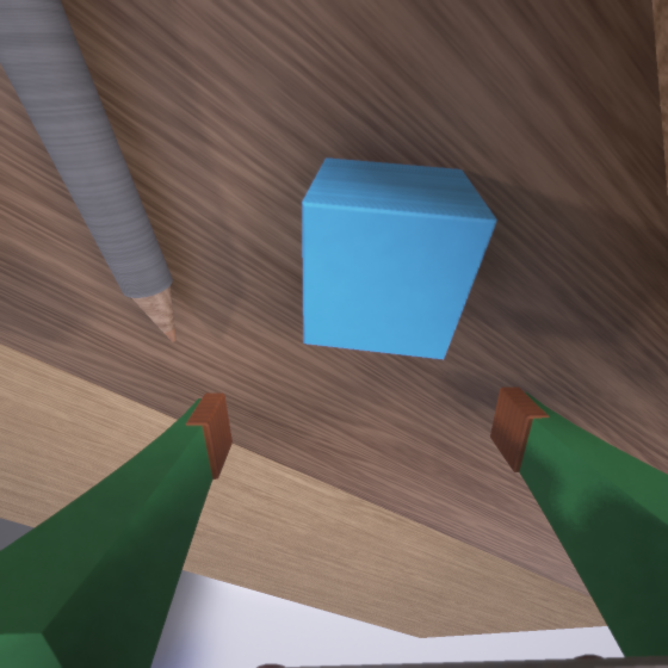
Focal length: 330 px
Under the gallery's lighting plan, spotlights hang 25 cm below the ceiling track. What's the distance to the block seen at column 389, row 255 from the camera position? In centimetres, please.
7.2 cm.
